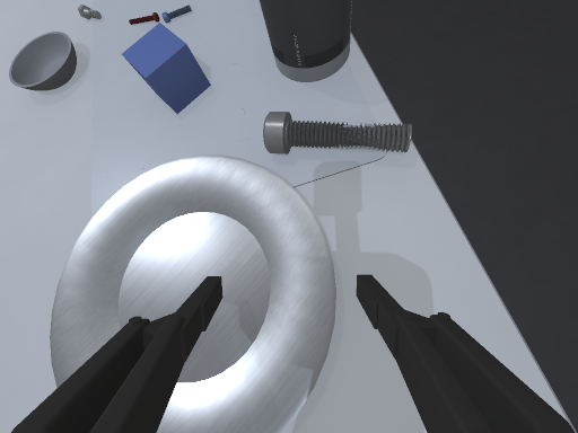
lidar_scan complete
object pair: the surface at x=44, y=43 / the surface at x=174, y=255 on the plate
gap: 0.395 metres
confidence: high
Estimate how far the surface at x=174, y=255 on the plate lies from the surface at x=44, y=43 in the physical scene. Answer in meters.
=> 0.395 metres
